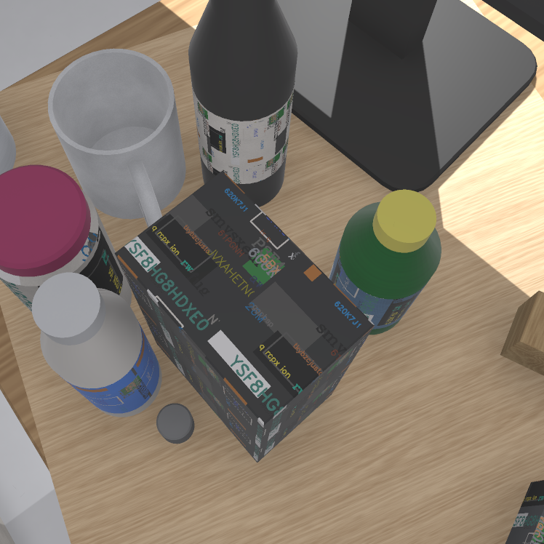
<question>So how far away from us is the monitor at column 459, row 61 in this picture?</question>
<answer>530 mm.</answer>
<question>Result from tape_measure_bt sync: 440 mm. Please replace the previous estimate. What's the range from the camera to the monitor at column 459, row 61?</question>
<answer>440 mm.</answer>
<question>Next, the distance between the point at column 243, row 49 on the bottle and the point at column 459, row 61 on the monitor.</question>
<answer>210 mm.</answer>
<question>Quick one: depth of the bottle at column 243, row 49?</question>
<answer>281 mm.</answer>
